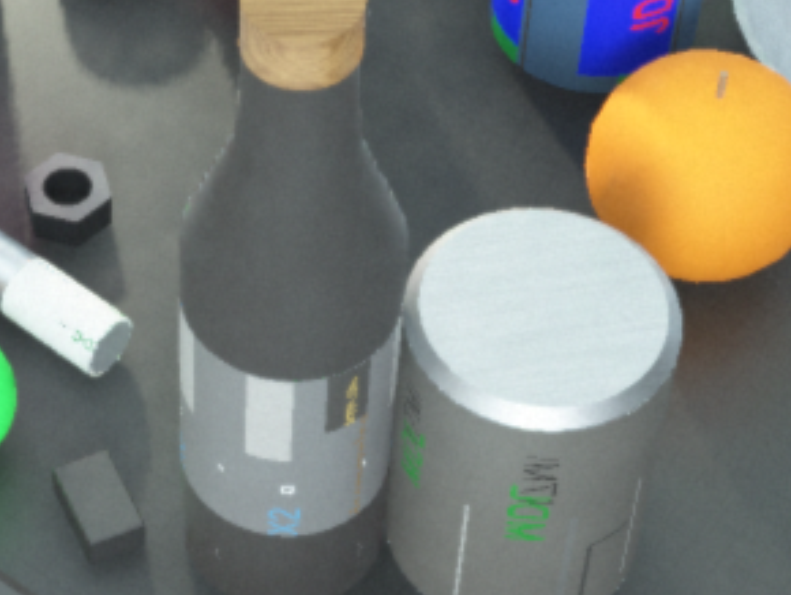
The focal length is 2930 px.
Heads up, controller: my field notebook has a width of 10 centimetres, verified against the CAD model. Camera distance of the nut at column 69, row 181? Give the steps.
Physical size: about 2.7 cm
Edge pixels: (25, 200), (110, 200)
Size in the image = 110 - 25 = 85 px
Distance from the camera = focal length * physical size / size in the image = 2930 * 2.7 / 85 = 93.1 cm
